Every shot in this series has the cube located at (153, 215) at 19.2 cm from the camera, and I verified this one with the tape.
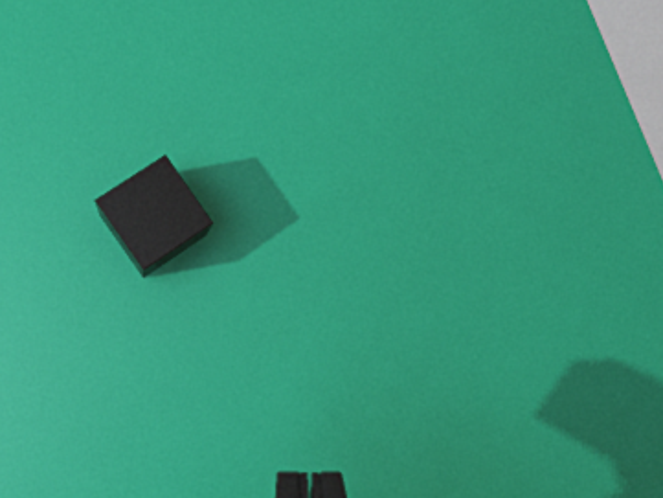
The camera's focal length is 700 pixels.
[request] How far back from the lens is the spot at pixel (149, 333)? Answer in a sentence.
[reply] The spot at pixel (149, 333) sits 21 cm from the camera.
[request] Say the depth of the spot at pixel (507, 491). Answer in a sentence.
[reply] Along the camera's viewing axis, the spot at pixel (507, 491) is 23.4 cm out.
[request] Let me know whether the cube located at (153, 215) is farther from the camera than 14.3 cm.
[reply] Yes
